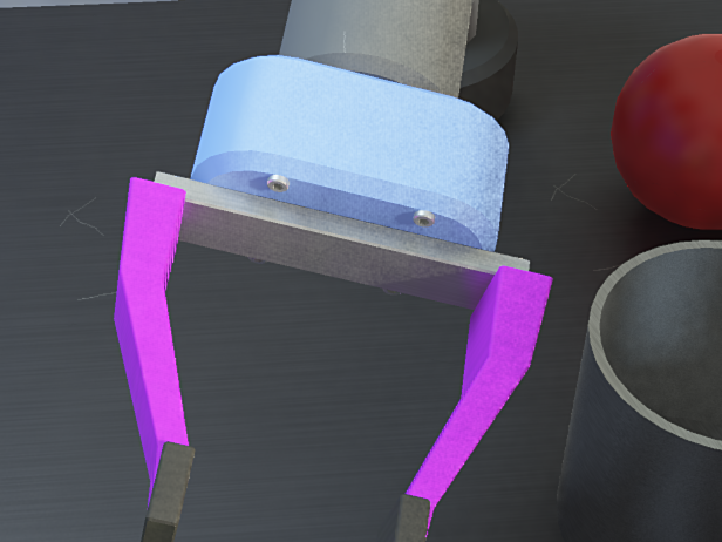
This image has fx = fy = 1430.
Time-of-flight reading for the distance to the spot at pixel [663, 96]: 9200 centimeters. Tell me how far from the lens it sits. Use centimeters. It looks closer to 51.3 centimeters, so I'd double-check that 9200 centimeters.
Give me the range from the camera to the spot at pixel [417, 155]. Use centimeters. around 32.7 centimeters
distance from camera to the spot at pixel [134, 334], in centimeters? around 30.3 centimeters
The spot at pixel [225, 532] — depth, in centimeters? around 45 centimeters
